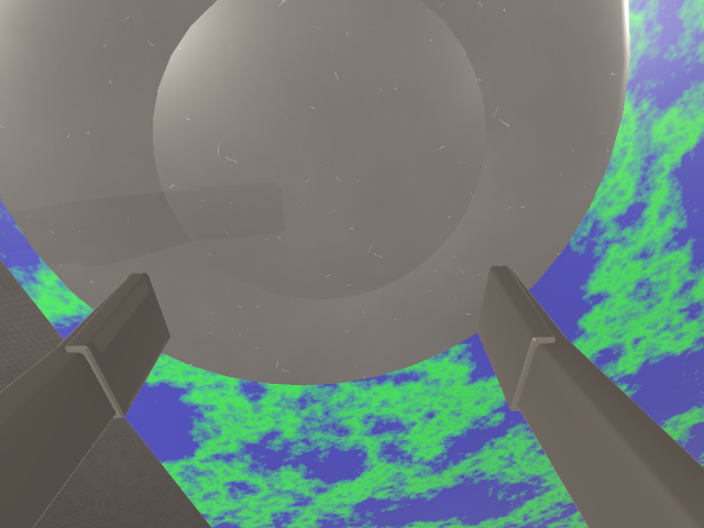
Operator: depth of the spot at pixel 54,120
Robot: Approx. 13.8 cm
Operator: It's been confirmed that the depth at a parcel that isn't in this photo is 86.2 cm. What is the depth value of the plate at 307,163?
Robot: Approx. 16.8 cm
